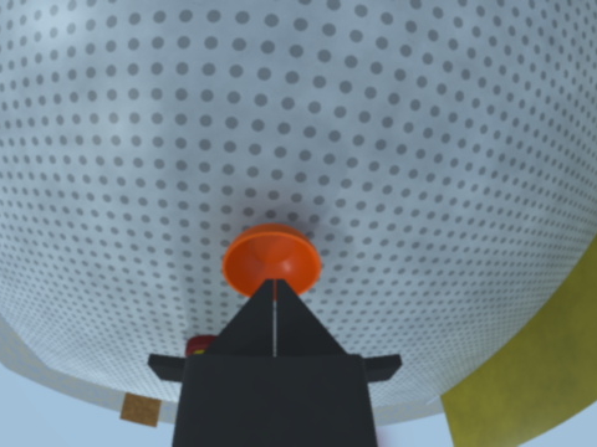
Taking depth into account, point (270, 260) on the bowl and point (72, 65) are 25.5 centimeters apart.
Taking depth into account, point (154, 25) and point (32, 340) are 71 centimeters apart.
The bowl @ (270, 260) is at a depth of 27.5 centimeters.
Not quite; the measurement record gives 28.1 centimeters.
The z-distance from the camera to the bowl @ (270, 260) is 28.1 centimeters.
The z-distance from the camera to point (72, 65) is 14.8 centimeters.
